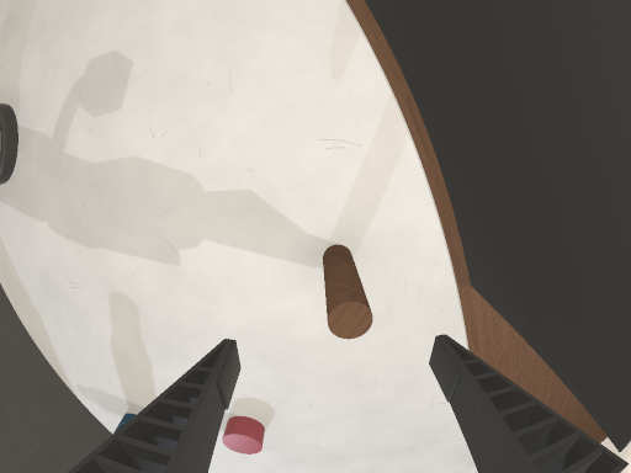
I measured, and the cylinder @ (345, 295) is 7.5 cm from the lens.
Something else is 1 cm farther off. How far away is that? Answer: 8.5 cm
